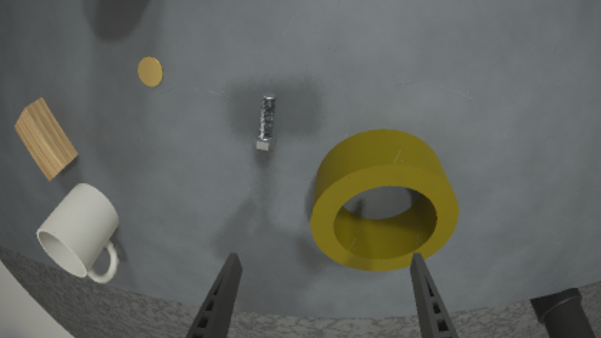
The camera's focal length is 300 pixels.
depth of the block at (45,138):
237 mm.
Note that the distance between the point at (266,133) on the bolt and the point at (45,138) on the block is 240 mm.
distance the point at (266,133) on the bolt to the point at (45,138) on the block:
240 mm.
